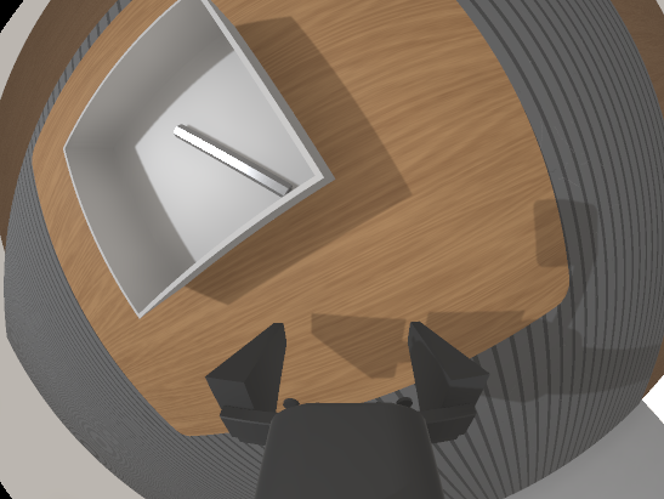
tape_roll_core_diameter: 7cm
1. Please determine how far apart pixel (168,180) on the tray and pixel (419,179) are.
14.7cm
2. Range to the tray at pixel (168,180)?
Estimated at 13.4cm.
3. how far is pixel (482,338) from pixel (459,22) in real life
20.2cm or so.
